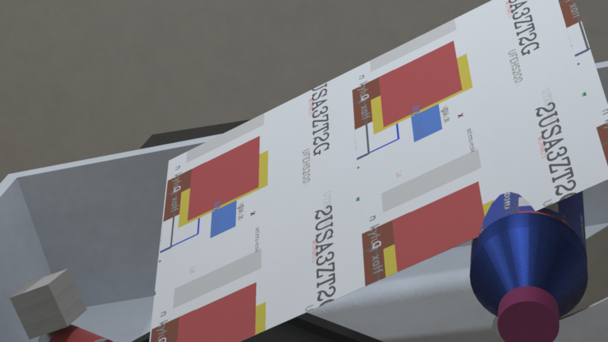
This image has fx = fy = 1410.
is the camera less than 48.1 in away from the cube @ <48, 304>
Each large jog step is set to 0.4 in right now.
yes
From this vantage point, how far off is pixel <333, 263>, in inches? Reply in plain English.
The range from the camera to pixel <333, 263> is 31 in.
